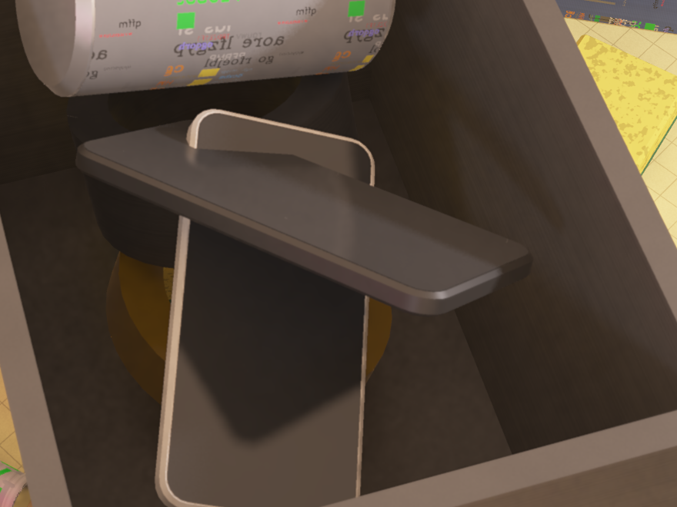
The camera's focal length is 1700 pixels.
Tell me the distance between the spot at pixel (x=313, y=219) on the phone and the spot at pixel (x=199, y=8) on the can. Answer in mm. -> 87 mm
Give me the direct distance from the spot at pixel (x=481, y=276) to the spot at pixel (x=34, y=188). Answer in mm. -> 317 mm
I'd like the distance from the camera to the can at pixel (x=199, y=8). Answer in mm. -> 566 mm
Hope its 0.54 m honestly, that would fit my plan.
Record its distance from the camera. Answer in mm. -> 566 mm
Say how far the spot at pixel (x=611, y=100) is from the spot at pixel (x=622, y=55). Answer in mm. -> 27 mm
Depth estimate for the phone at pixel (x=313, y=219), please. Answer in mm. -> 532 mm
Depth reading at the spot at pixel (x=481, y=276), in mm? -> 513 mm
